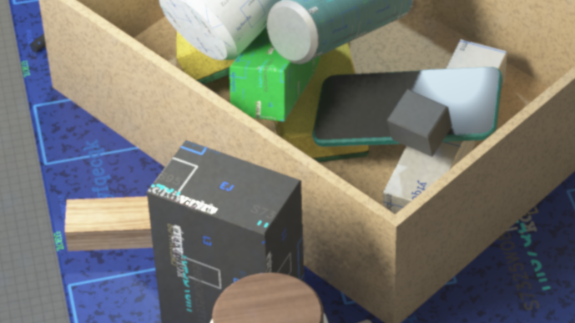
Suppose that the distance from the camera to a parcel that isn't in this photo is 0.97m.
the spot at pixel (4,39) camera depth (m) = 3.03
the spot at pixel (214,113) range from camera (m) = 1.51
